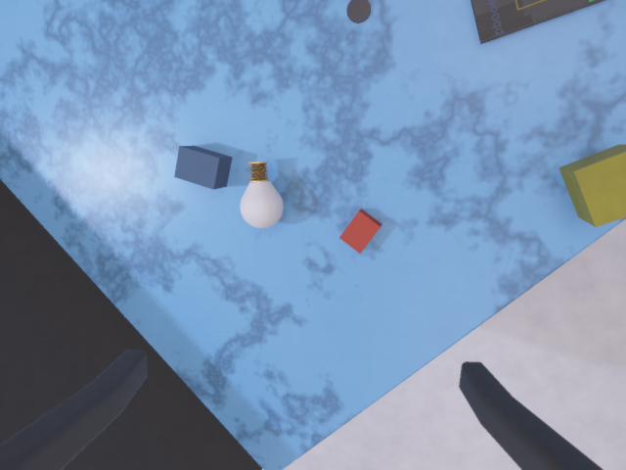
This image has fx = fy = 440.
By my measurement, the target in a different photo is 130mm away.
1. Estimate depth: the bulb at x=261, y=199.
365mm
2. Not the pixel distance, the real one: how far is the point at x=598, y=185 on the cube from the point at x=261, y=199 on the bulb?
242mm
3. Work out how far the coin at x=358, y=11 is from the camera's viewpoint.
344mm
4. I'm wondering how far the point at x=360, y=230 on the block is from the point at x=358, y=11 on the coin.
173mm
